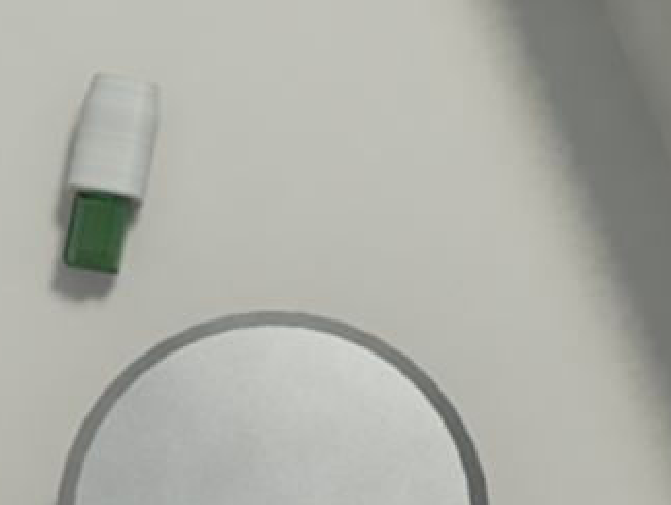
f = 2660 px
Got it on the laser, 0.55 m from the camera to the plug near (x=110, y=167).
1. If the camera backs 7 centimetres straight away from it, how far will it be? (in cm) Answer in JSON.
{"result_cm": 62}
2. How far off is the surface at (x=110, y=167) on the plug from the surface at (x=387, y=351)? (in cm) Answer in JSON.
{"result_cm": 7.3}
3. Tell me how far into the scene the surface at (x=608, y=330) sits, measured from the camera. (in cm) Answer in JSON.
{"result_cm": 55.7}
